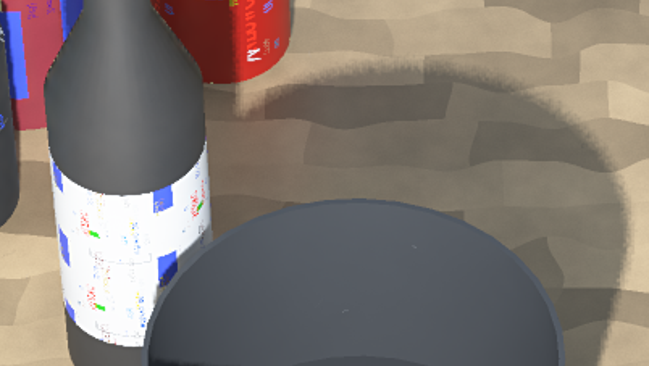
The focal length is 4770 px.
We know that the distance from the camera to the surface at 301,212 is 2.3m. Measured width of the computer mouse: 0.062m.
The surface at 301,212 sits 2.3m from the camera.
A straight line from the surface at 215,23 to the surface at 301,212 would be 0.2m long.
